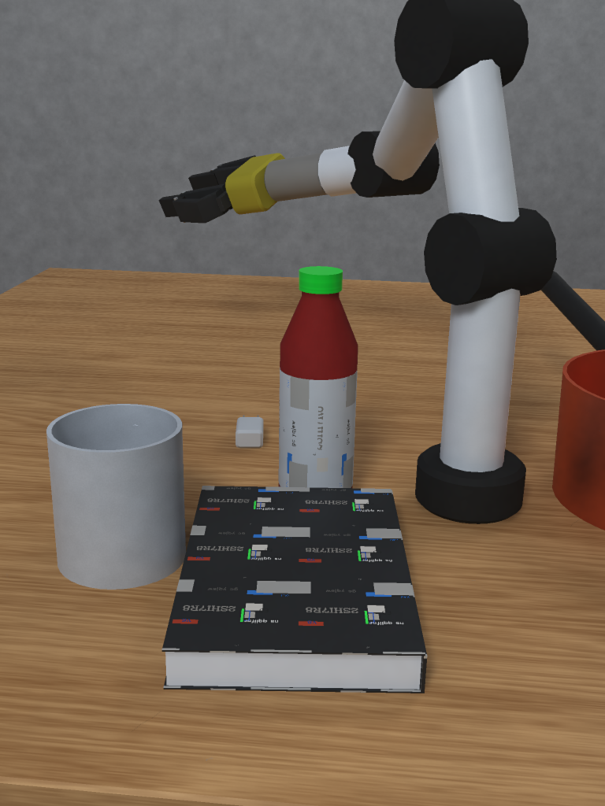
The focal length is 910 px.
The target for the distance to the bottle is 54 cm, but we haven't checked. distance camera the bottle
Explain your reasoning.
Actual span ~ 5.4 cm
Edges: (280, 376), (356, 377)
Apparent span = sqrt((356 - 280)**2 + (377 - 376)**2) = 76 px
Distance from the camera = focal length * actual span / apparent span = 910 * 5.4 / 76 = 64.7 cm
